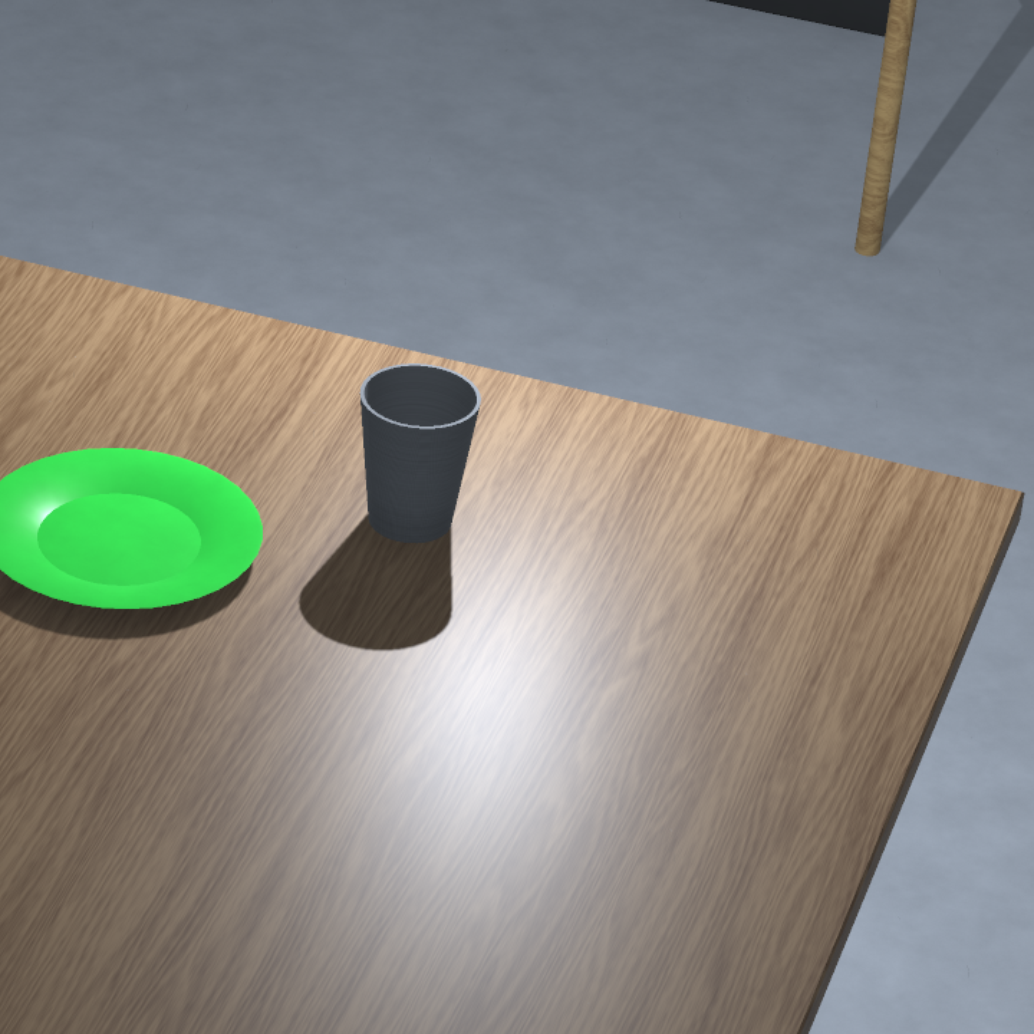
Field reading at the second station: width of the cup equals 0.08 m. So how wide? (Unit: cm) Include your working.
Real size ≈ 8.0 cm (as stated)
Answer: 8.0 cm
